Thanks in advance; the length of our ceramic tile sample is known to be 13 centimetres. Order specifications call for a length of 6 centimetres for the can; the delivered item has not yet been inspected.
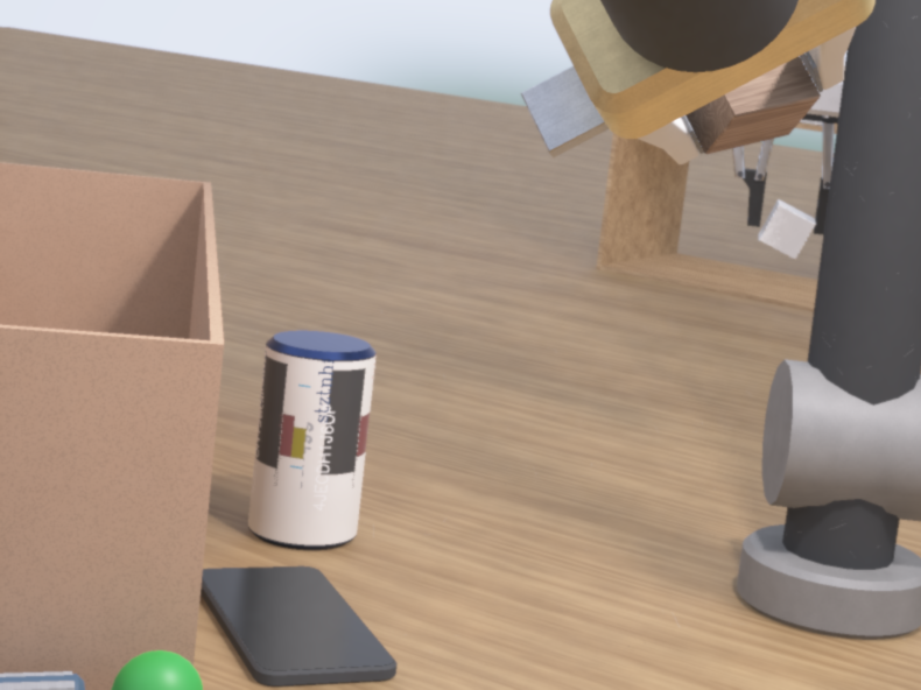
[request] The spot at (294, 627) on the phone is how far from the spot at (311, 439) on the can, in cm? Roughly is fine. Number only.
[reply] 16
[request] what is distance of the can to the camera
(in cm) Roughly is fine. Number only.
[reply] 103
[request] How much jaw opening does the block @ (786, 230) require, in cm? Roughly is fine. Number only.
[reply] 3
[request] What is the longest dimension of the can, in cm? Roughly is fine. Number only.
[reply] 13
